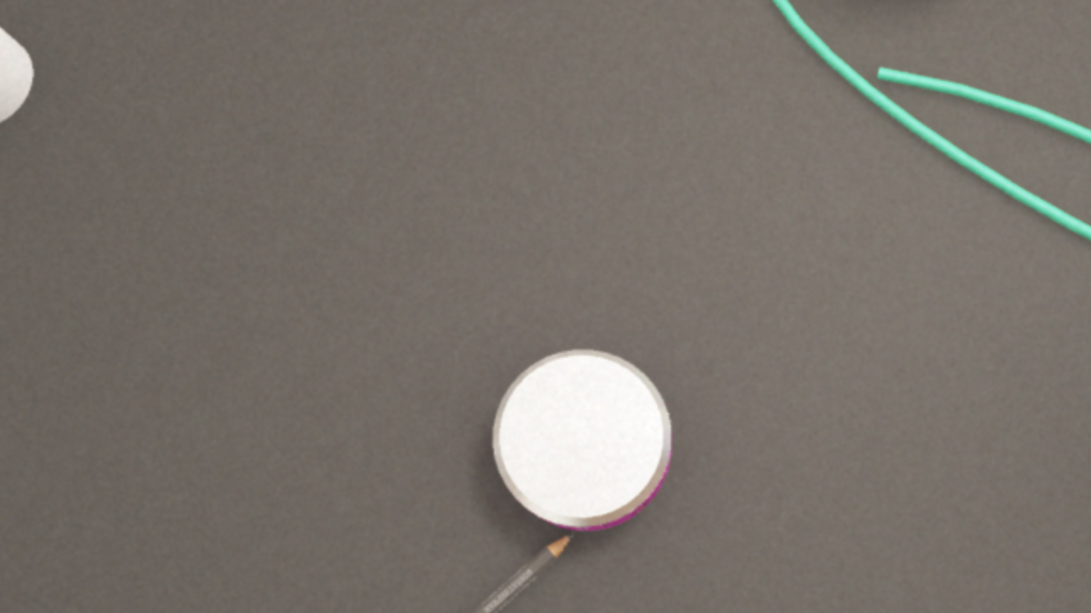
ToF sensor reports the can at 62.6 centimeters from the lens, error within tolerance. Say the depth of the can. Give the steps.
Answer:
Depth = 62.6 cm, as given
No estimate is needed, so the answer is 62.6 cm.
